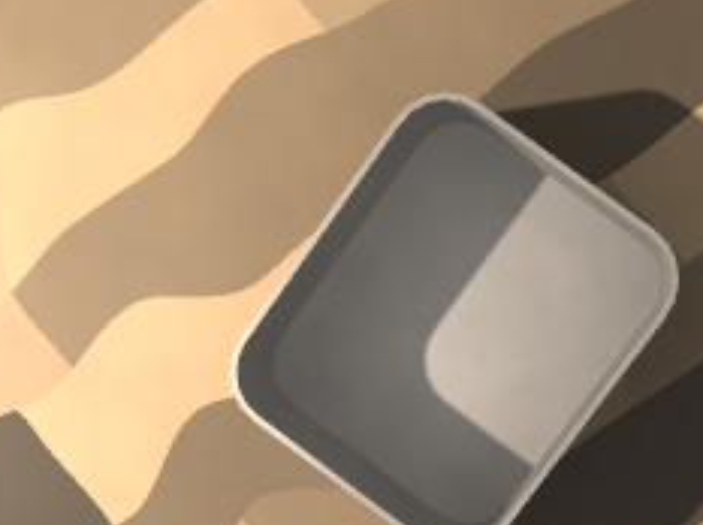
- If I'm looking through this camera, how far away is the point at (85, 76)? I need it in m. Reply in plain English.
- The point at (85, 76) is at a depth of 0.519 m.
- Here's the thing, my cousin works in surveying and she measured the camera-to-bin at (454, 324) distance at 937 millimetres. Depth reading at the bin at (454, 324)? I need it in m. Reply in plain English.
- Seen from the camera, the bin at (454, 324) lies at a depth of 0.937 m.
